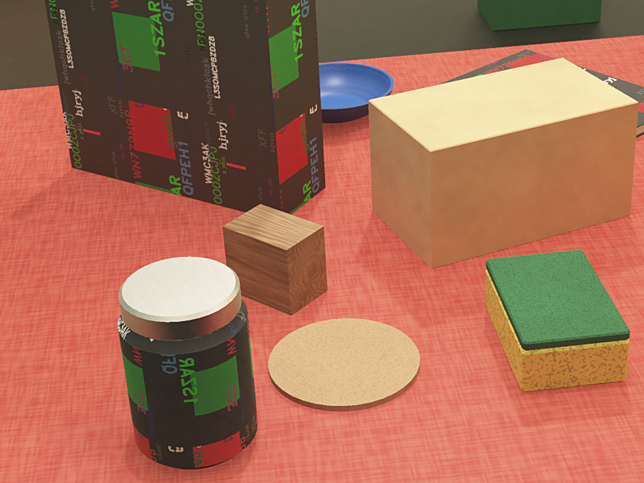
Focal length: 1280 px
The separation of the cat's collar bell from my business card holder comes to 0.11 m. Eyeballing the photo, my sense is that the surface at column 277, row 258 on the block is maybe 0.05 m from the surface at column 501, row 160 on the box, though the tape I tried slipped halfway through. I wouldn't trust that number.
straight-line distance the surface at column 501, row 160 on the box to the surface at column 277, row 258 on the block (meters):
0.17
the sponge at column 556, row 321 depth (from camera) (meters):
0.74
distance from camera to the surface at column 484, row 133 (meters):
0.84
